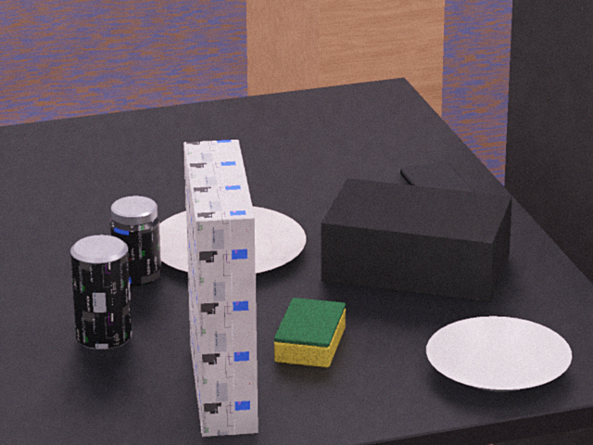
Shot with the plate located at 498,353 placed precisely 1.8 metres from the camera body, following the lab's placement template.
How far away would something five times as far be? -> 9 metres
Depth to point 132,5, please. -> Roughly 4.3 metres
